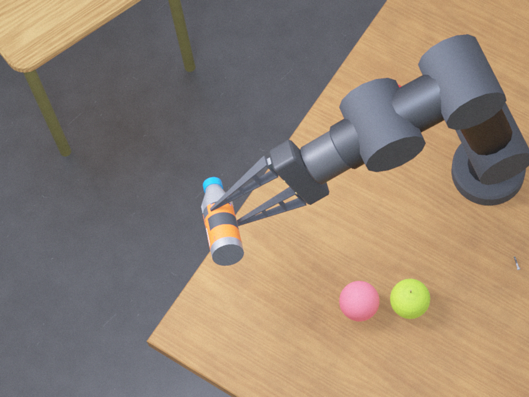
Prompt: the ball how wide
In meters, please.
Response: 0.06 metres

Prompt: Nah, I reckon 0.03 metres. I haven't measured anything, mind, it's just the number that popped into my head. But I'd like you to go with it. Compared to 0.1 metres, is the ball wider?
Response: no

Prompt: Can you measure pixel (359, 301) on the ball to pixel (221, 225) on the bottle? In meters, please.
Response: 0.29 metres

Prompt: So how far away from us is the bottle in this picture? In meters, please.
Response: 2.14 metres

